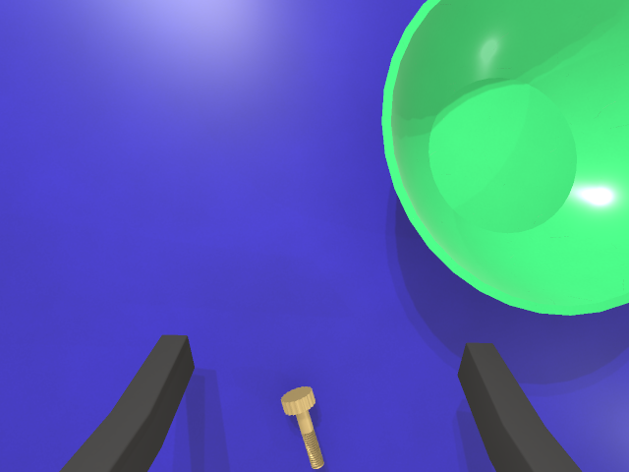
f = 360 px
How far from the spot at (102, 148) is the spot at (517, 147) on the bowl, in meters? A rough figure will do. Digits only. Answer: 0.17
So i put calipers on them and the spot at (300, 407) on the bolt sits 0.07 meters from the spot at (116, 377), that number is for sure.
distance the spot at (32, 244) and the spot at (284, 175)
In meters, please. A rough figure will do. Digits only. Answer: 0.1
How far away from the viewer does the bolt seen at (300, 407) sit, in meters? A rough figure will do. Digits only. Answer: 0.13
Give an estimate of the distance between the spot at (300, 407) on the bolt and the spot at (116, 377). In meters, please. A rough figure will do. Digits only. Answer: 0.07
